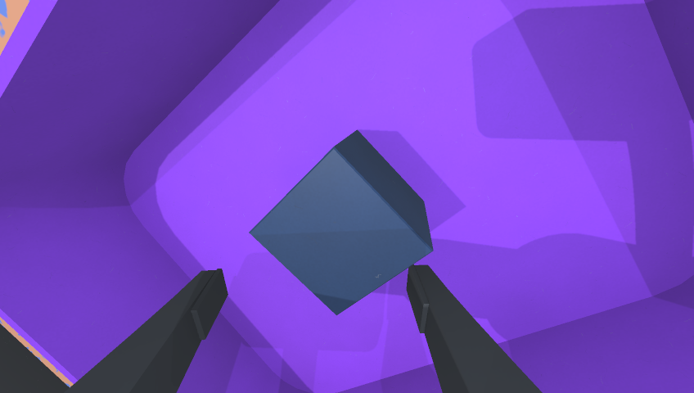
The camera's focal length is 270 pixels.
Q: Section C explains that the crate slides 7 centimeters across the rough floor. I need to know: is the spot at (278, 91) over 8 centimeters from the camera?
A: yep
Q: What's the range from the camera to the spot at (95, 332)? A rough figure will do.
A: The depth is 11 centimeters.
